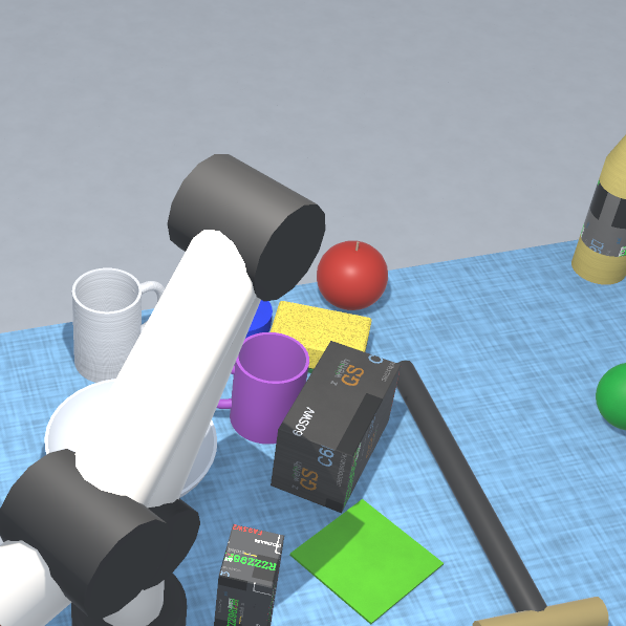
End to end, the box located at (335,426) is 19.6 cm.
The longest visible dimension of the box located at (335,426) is 19.6 cm.
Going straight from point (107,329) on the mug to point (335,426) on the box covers 31.6 cm.
